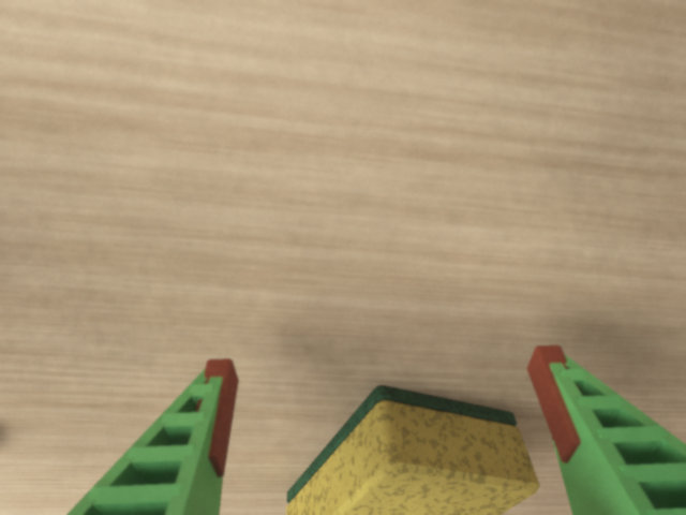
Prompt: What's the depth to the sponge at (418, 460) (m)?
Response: Around 0.16 meters.

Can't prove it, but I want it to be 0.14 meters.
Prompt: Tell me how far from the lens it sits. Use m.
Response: Around 0.16 meters.

